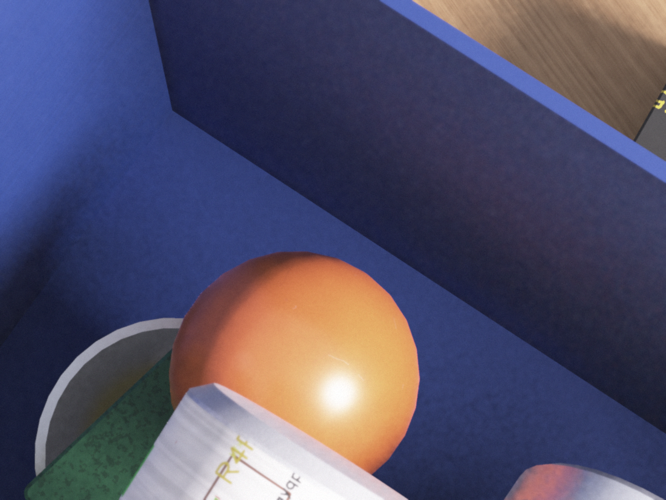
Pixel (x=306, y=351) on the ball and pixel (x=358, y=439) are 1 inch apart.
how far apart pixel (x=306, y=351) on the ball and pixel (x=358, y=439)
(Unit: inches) I get 1 inch.
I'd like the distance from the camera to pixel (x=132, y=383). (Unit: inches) The camera is 24.2 inches from pixel (x=132, y=383).
